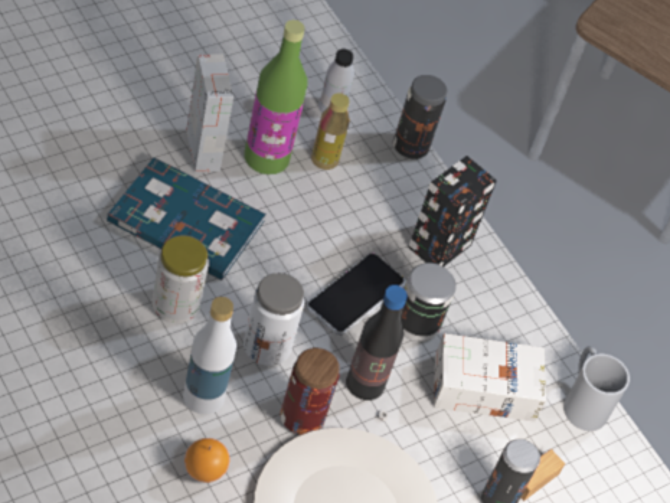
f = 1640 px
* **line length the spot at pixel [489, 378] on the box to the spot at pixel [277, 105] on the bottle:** 0.53 metres.
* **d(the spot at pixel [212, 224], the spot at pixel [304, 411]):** 0.39 metres.
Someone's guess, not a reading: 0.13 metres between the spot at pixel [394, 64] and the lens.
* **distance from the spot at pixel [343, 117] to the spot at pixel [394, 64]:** 1.58 metres.
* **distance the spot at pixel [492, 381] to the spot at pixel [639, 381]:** 1.35 metres.
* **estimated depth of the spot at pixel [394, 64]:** 4.15 metres.
